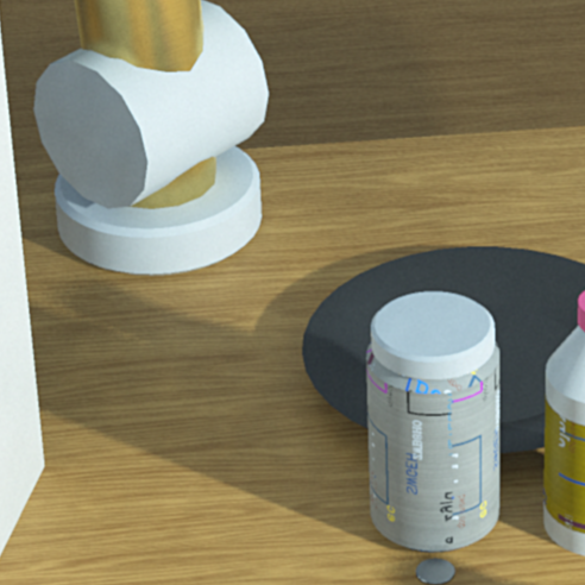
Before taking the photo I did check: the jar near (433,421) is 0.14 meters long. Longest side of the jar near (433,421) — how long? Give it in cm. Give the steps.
Real size ≈ 14.0 cm (given)
No estimate is needed, so the answer is 14.0 cm.
